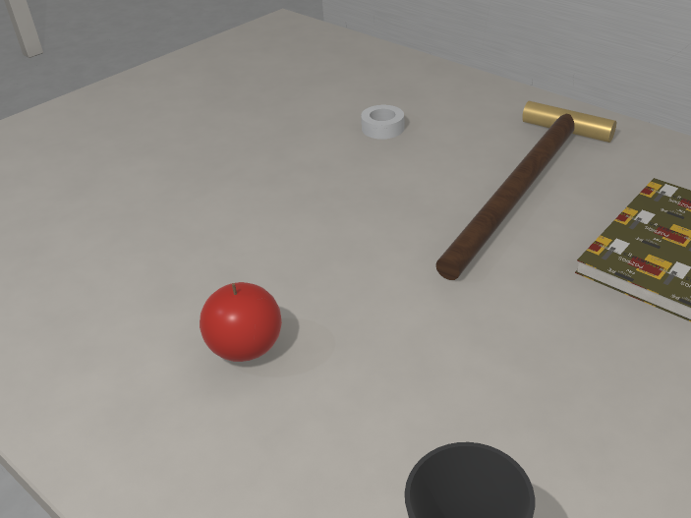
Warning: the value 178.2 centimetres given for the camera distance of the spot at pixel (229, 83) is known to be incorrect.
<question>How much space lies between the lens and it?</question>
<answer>105.4 centimetres.</answer>
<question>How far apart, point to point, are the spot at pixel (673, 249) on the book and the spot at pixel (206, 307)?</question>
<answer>43 centimetres.</answer>
